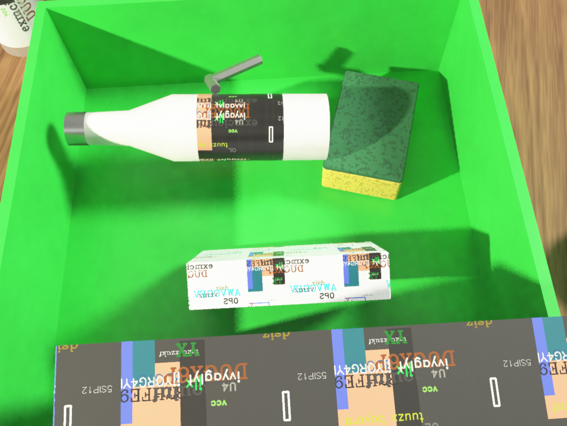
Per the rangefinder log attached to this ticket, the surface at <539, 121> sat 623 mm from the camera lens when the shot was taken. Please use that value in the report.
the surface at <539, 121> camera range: 623 mm.
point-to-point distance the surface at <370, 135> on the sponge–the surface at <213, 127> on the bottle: 152 mm.
